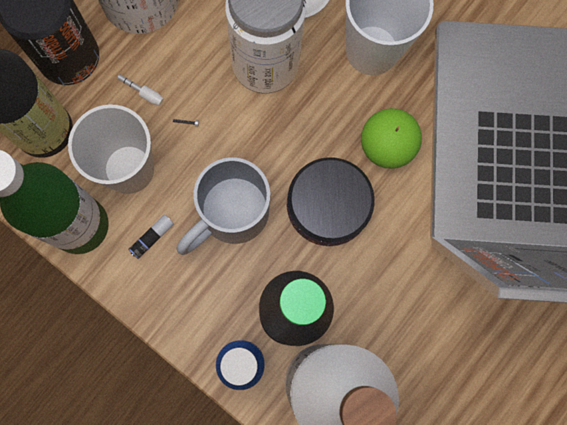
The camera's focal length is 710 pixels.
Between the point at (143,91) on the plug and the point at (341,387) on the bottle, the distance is 41 cm.
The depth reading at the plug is 73 cm.
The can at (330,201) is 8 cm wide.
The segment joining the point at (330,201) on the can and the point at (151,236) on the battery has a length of 17 cm.
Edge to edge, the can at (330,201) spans 8 cm.
